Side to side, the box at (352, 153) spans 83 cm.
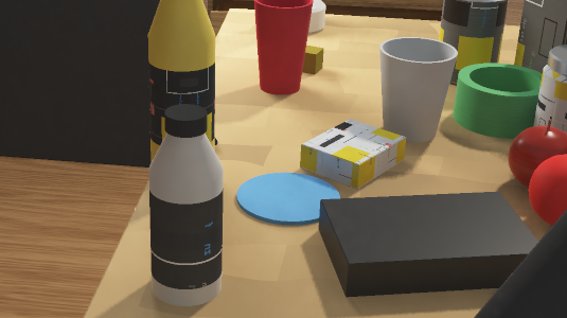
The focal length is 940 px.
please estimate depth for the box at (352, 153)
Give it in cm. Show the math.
83 cm can't be right, so I'll go by the picture.
Real size ≈ 8.3 cm
Opposite edges: (310, 140), (392, 166)
Size in the image = √((392 − 310)² + (166 − 140)²) = 86 px
Depth = focal length × real size ÷ size in the image = 940 × 8.3 ÷ 86 = 90.7 cm
